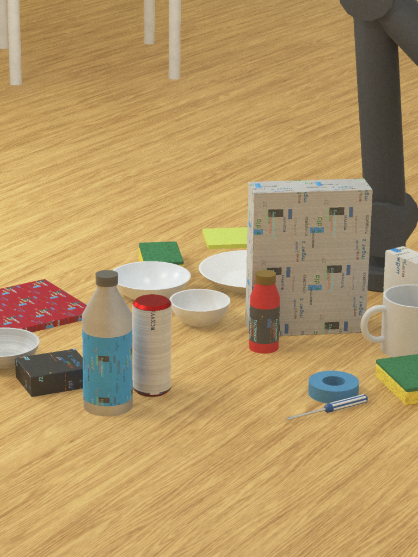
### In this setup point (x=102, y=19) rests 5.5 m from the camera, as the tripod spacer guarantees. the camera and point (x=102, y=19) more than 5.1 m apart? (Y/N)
Y.

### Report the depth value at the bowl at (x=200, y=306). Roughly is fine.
3.1 m.

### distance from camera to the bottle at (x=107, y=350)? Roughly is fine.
2.6 m.

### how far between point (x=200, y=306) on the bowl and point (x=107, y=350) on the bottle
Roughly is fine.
0.5 m.

